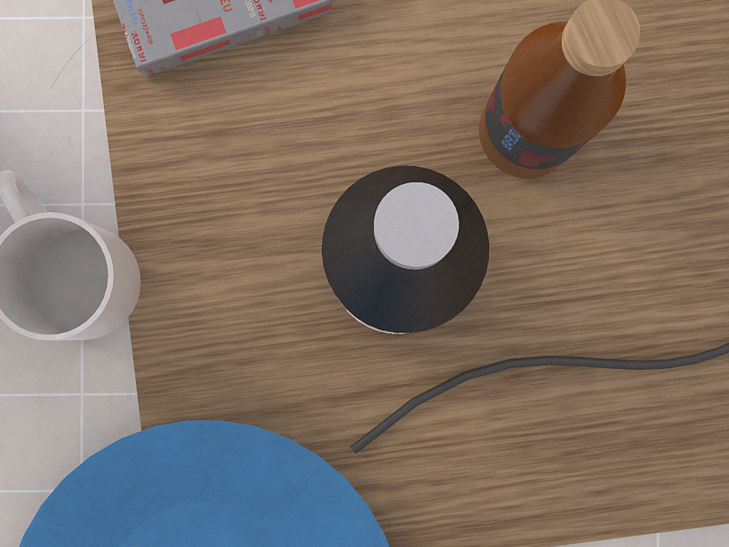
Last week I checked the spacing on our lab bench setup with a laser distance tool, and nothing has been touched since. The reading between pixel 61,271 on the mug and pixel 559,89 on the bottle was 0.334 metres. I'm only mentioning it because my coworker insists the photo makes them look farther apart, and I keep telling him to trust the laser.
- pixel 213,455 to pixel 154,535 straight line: 0.063 metres
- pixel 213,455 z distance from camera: 0.688 metres
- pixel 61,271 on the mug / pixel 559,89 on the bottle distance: 0.334 metres
